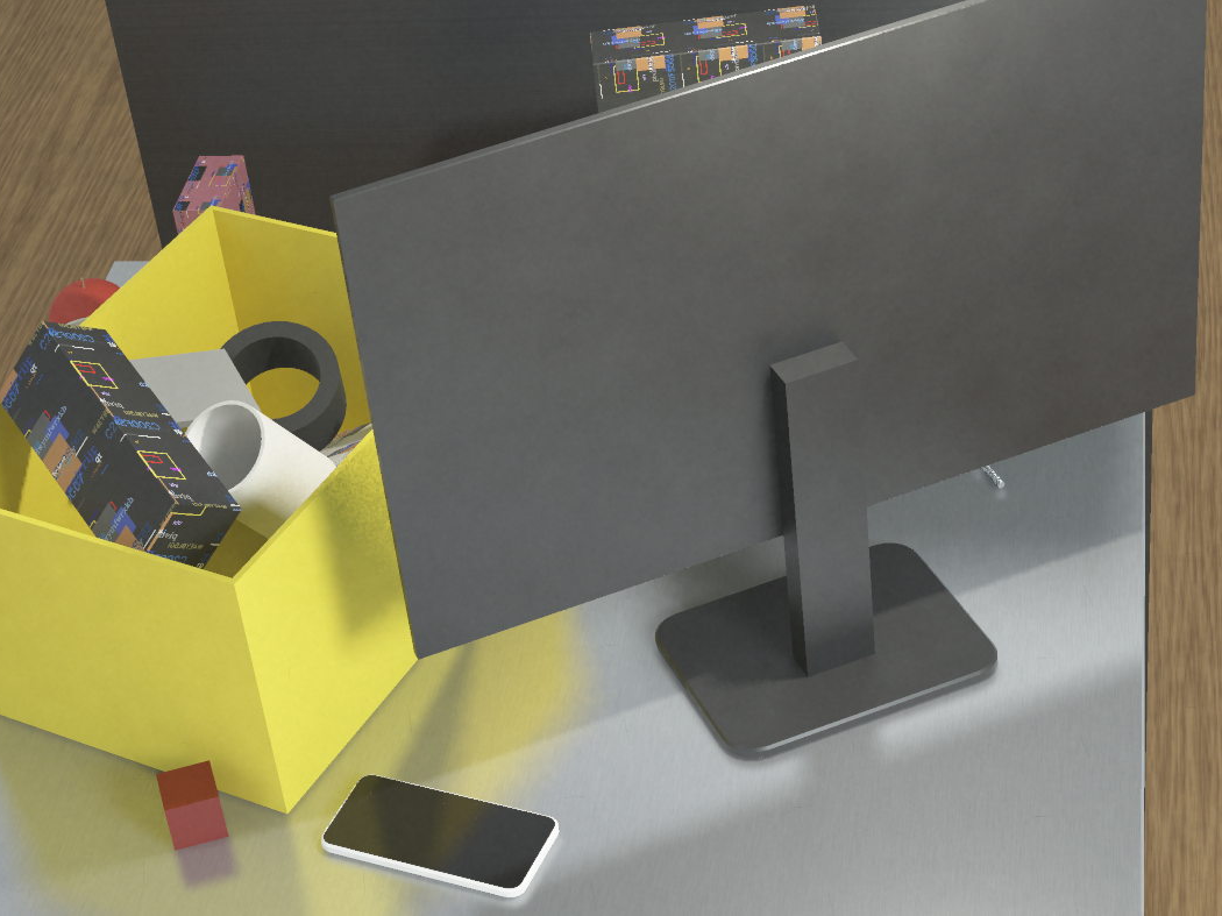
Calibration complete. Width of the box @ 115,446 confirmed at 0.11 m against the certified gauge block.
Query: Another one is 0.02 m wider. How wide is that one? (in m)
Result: That comes to 0.13 m.
